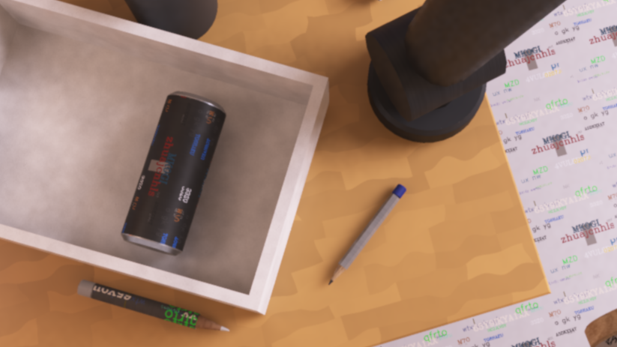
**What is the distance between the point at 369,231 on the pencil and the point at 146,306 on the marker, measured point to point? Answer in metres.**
The straight-line distance between the point at 369,231 on the pencil and the point at 146,306 on the marker is 0.201 m.

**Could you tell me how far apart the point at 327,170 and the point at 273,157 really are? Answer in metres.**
Measured in 3D, the distance from the point at 327,170 to the point at 273,157 is 0.05 m.

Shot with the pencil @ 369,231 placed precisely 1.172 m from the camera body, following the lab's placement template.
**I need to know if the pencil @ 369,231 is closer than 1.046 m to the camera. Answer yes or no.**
No

